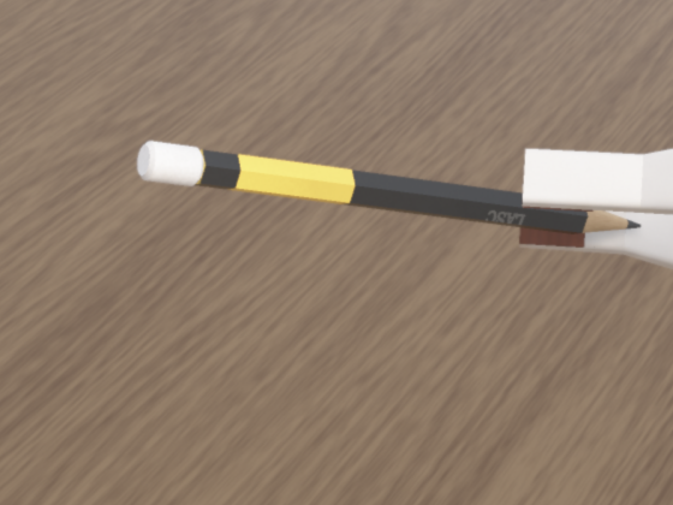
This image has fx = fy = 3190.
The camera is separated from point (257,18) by 4.244 metres.
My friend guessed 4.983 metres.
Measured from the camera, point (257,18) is 4.244 metres away.
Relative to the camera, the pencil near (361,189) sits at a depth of 0.755 metres.
